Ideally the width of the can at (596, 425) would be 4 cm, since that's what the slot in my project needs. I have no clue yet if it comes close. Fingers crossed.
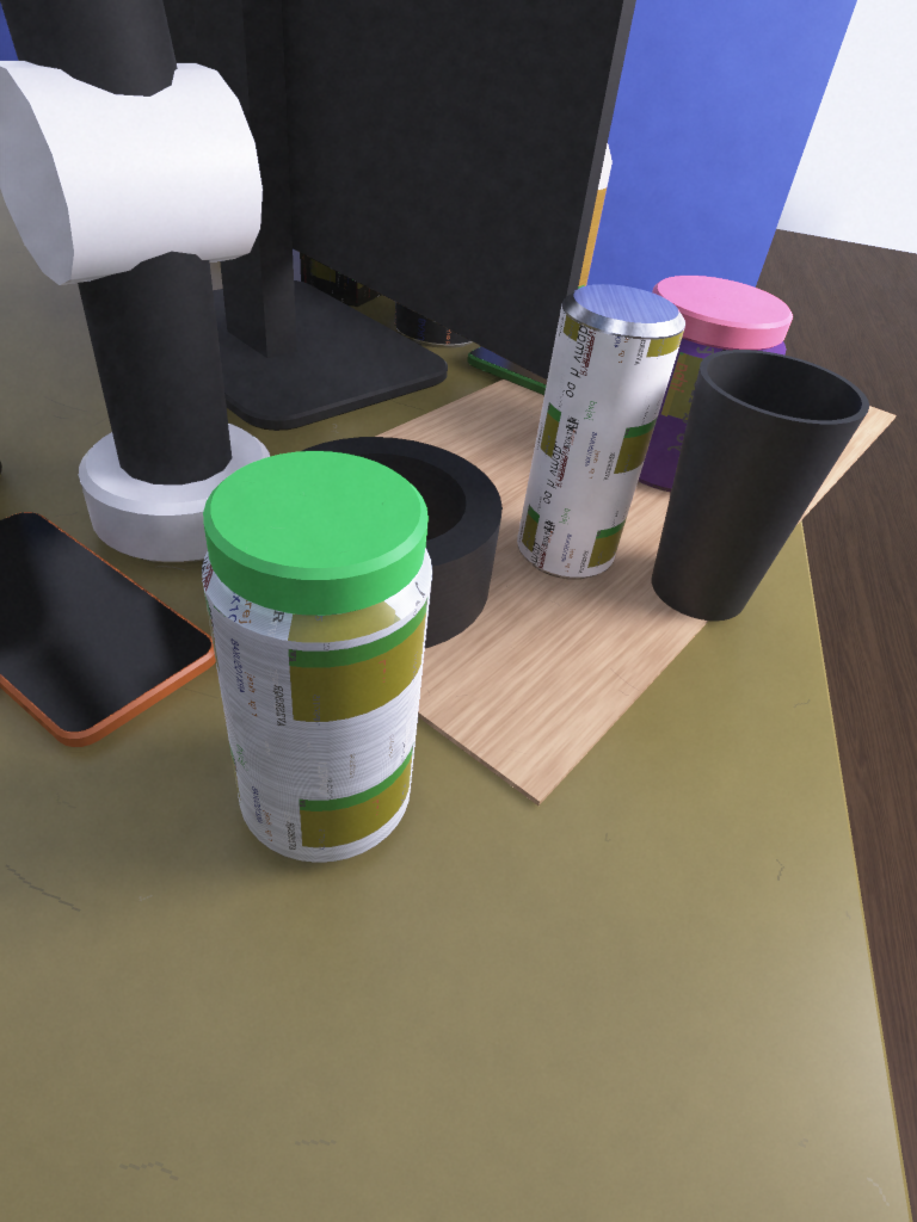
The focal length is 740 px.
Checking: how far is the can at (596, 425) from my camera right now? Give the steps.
Actual size ≈ 5.1 cm
Edges: (539, 418), (647, 445)
Size in the image = sqrt((647 - 539)^2 + (445 - 418)^2) = 111 px
Depth = focal length * actual size / size in the image = 740 * 5.1 / 111 = 34.0 cm
